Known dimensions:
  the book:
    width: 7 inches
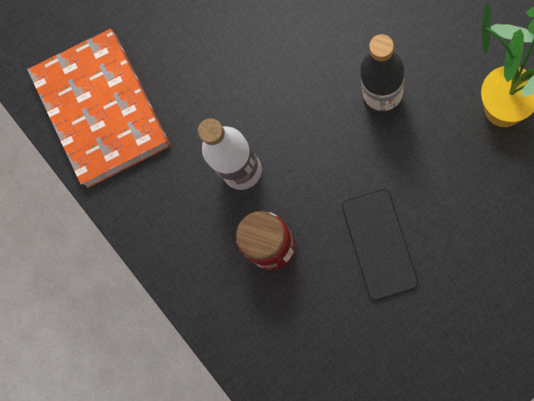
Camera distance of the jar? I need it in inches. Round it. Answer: 57
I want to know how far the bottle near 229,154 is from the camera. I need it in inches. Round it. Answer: 56
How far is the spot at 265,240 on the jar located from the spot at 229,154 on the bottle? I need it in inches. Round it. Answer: 6
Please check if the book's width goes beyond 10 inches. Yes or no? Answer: no
